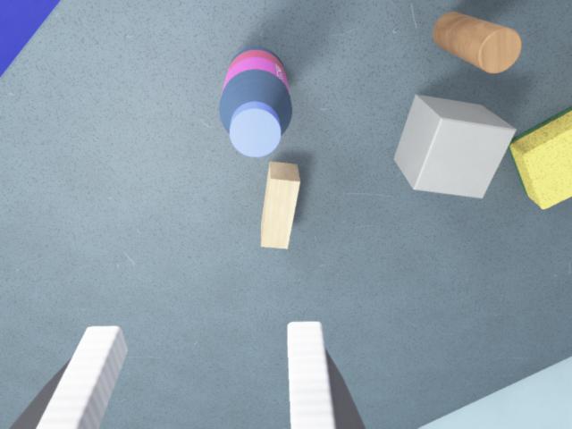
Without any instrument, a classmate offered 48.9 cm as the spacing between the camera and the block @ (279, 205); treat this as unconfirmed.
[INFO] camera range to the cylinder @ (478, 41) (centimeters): 26.7
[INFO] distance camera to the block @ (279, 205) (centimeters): 37.7
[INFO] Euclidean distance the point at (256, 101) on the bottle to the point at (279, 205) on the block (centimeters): 14.4
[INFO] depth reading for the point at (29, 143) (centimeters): 37
